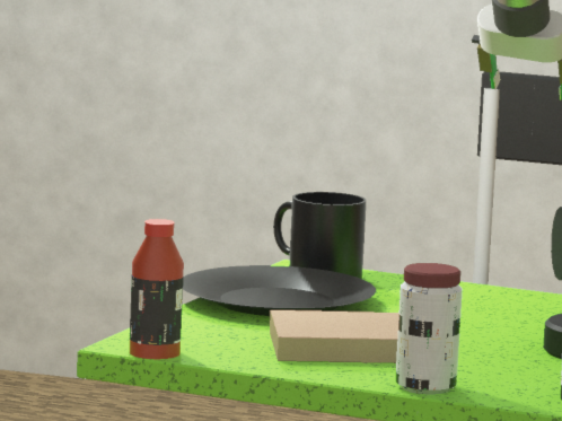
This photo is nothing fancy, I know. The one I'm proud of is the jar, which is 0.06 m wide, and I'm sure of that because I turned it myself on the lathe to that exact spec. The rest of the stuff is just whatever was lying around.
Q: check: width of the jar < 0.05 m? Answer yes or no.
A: No
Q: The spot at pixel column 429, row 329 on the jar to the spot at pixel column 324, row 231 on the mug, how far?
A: About 0.5 m
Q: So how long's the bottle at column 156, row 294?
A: About 0.14 m
